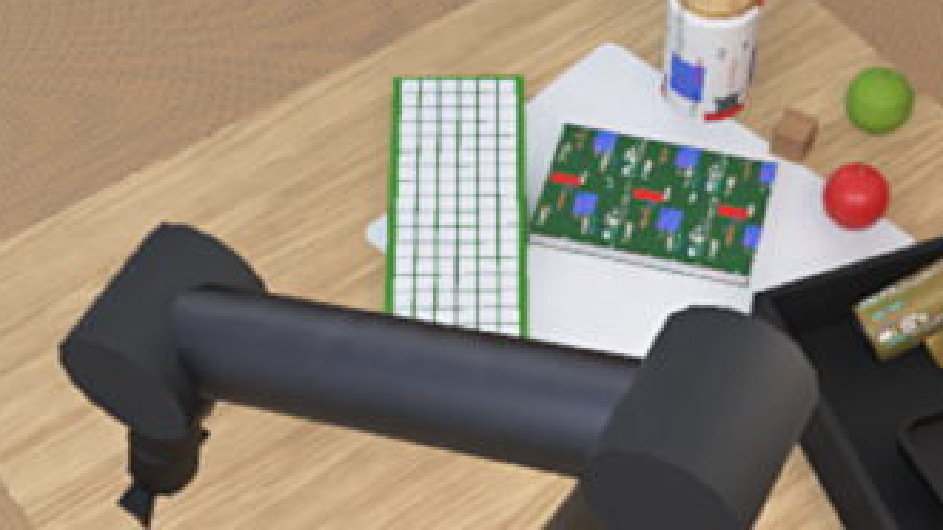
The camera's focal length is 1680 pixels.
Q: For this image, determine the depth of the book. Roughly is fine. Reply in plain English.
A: I'd estimate 1.6 m.
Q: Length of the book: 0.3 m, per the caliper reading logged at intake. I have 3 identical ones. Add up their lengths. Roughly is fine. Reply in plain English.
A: It works out to 0.9 m.
